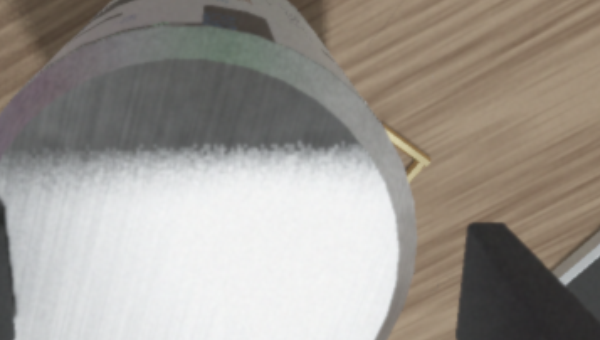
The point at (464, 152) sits 9 in from the camera.
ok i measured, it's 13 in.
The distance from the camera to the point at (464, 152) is 13 in.
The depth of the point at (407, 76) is 12 in.
